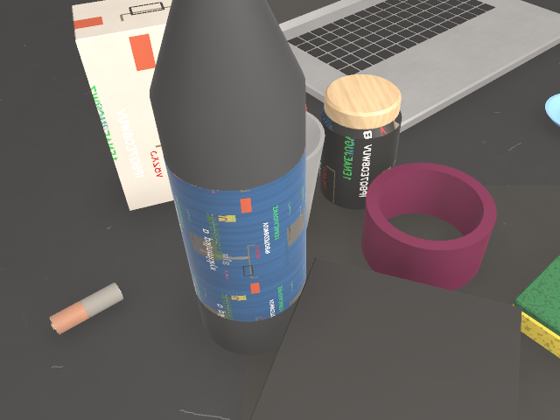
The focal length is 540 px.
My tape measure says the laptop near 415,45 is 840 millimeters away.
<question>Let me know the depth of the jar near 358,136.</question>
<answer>~525 millimeters</answer>
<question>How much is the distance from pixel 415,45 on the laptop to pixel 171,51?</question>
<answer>~625 millimeters</answer>
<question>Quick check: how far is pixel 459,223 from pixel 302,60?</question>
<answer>~381 millimeters</answer>
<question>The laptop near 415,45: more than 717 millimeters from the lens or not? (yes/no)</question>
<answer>yes</answer>
